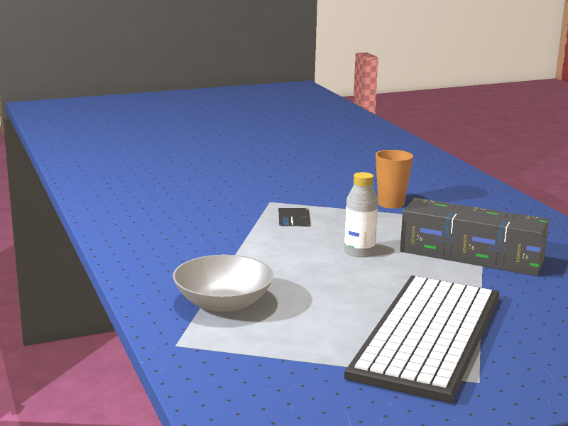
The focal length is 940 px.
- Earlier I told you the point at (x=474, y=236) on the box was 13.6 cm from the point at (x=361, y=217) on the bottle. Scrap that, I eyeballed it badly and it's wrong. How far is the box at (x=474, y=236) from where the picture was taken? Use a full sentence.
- The box at (x=474, y=236) sits 143.4 cm from the camera.
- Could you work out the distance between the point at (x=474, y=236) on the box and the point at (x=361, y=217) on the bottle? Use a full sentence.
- The straight-line distance between the point at (x=474, y=236) on the box and the point at (x=361, y=217) on the bottle is 17.5 cm.
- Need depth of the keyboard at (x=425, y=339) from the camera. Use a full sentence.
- The range from the camera to the keyboard at (x=425, y=339) is 118.7 cm.
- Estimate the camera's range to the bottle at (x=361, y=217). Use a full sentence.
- The camera sees the bottle at (x=361, y=217) at a depth of 144.6 cm.
